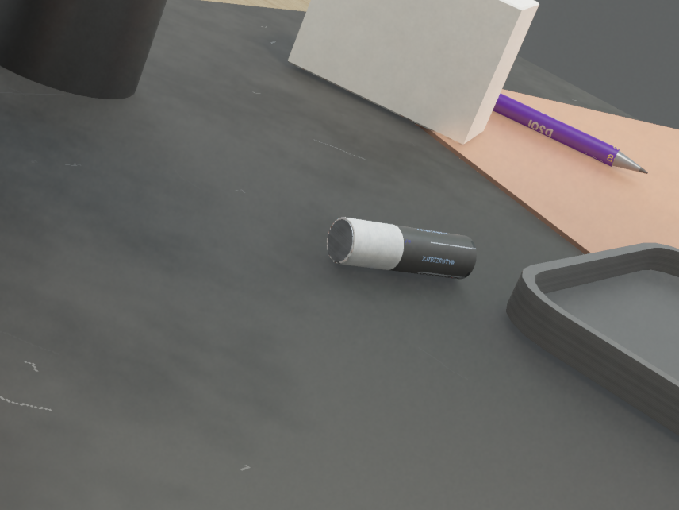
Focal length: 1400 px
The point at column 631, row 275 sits 519 millimeters from the camera.
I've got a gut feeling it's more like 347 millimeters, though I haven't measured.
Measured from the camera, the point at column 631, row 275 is 519 millimeters away.
